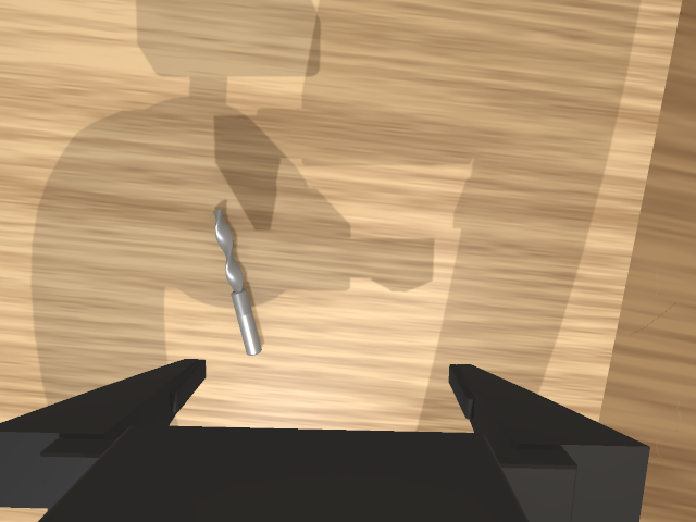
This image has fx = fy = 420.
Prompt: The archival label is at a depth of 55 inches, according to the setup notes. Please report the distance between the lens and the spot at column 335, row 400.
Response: 8.8 inches

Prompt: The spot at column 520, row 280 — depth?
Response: 8.5 inches

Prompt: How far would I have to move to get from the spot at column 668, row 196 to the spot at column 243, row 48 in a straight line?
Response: 8.8 inches

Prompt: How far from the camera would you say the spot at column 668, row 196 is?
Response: 8.3 inches

